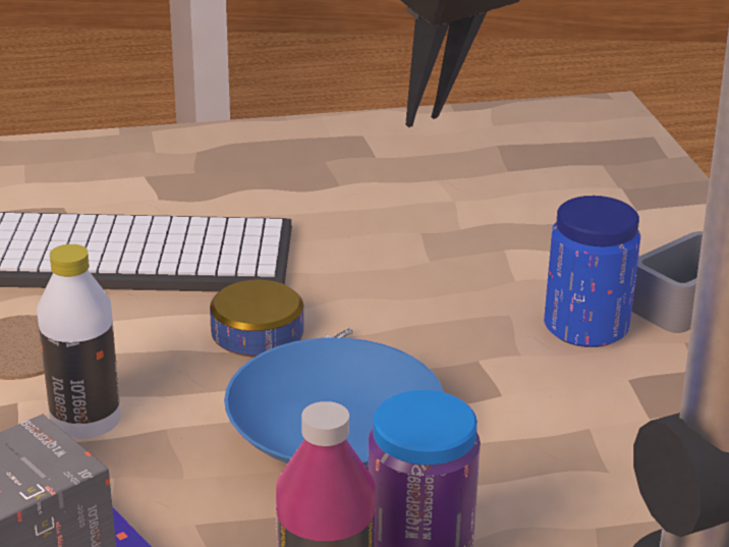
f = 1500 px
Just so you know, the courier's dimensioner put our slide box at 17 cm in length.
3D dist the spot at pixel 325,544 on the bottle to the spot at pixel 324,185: 72.8 cm
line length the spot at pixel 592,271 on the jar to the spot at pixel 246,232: 37.2 cm
